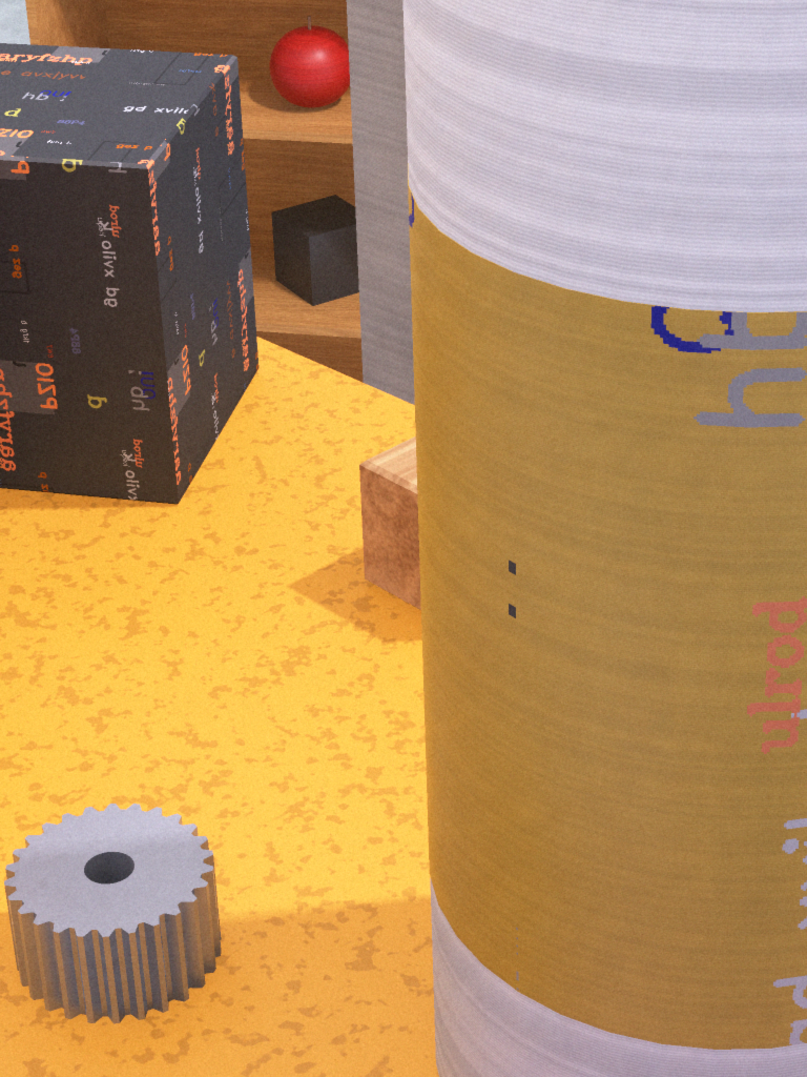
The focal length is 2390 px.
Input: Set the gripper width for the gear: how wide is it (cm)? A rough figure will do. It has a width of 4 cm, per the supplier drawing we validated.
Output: 4 cm
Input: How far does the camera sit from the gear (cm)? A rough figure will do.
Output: 45 cm
